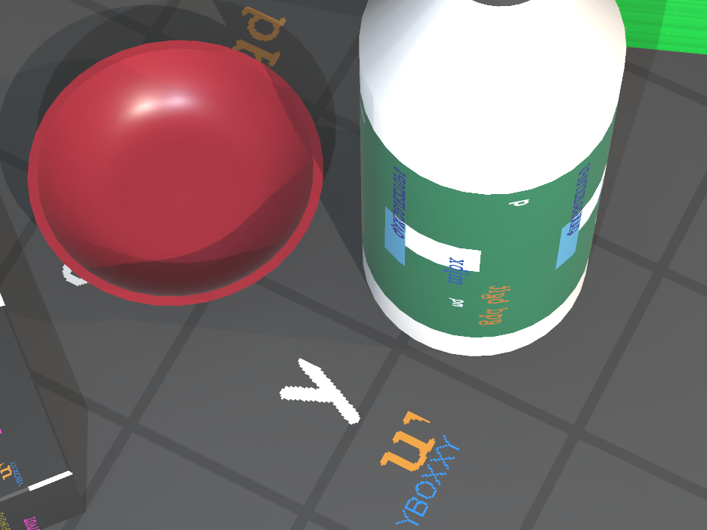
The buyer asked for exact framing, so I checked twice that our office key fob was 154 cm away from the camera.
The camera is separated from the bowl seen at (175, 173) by 78 cm.
